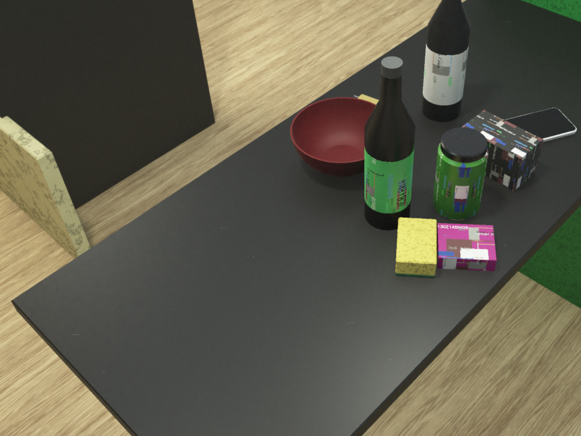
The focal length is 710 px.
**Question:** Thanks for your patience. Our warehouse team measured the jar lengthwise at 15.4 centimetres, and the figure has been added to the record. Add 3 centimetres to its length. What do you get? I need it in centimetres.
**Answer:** 18.4 centimetres

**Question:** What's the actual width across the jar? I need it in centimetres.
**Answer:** 7.6 centimetres

